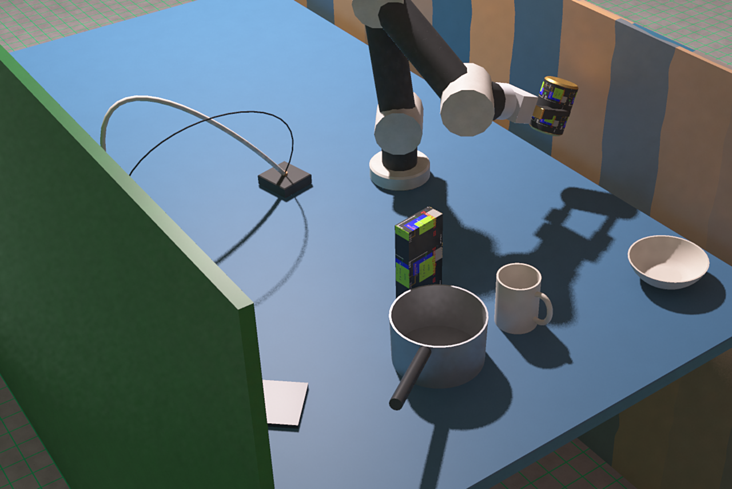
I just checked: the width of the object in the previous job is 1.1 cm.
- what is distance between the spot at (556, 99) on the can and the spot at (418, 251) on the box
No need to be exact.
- About 52 cm
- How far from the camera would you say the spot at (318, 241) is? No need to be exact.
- About 221 cm
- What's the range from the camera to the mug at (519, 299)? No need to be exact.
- About 192 cm
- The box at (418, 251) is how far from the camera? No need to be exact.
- About 195 cm
